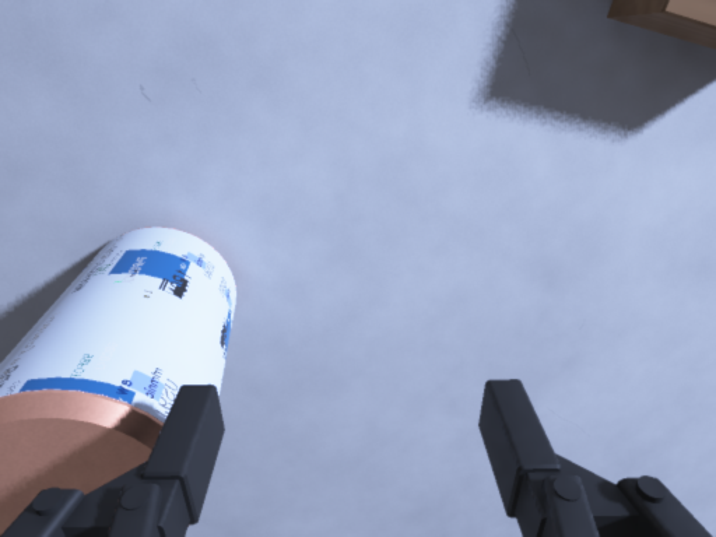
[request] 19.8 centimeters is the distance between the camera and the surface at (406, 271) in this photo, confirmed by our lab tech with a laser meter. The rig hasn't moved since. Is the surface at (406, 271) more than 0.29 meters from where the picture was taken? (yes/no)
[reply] no
